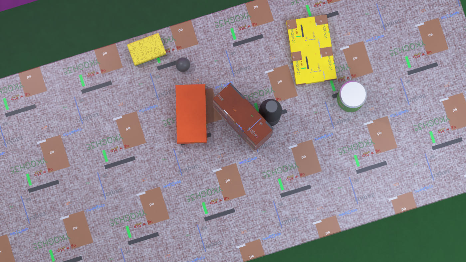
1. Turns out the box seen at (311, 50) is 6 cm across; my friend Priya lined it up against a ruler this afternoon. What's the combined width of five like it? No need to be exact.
That comes to 30 cm.
